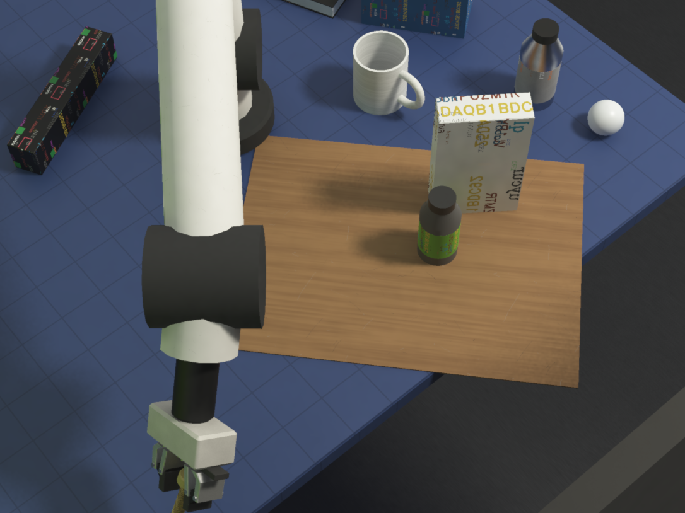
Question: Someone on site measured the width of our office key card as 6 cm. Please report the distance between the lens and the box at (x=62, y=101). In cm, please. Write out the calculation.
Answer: Physical size ≈ 5.5 cm
Edge pixels: (45, 88), (82, 112)
Size in the image = √((82 - 45)² + (112 - 88)²) = 44 px
Focal length ≈ 1230 px
Depth = focal length · physical size / size in the image = 1230 · 5.5 / 44 = 153.8 cm
